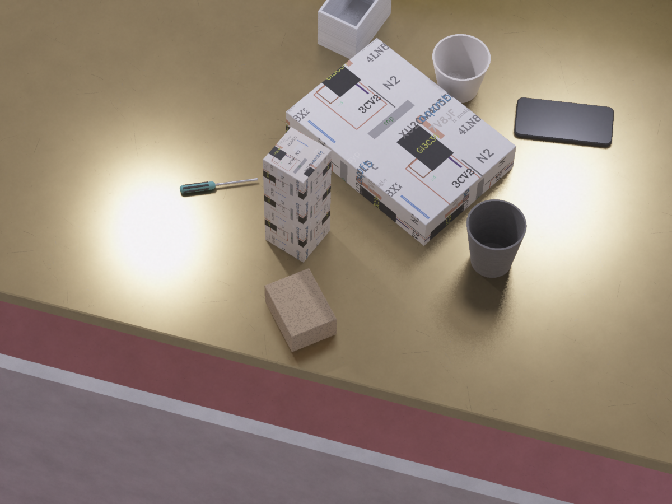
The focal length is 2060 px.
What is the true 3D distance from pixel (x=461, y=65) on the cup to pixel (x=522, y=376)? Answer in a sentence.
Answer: The segment joining pixel (x=461, y=65) on the cup and pixel (x=522, y=376) has a length of 55 cm.
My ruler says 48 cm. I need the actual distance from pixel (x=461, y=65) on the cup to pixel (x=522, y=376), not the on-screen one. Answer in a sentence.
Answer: The distance from pixel (x=461, y=65) on the cup to pixel (x=522, y=376) is 48 cm.
